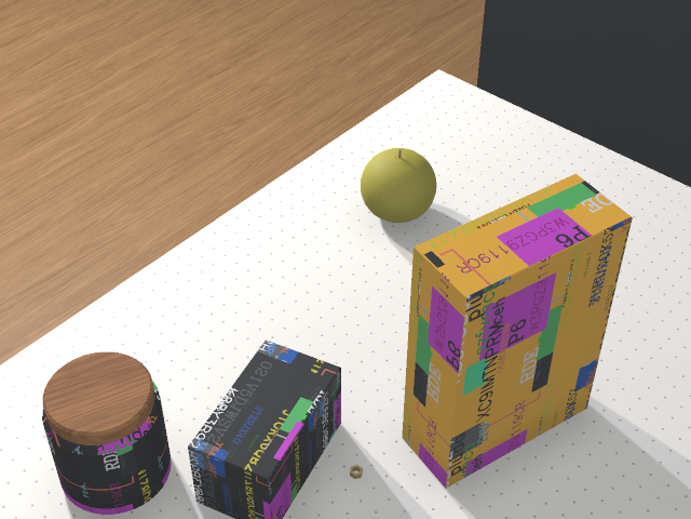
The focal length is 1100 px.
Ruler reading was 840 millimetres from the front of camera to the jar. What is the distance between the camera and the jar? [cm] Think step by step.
Depth = 84.0 cm (given)
So the depth is 84.0 cm.
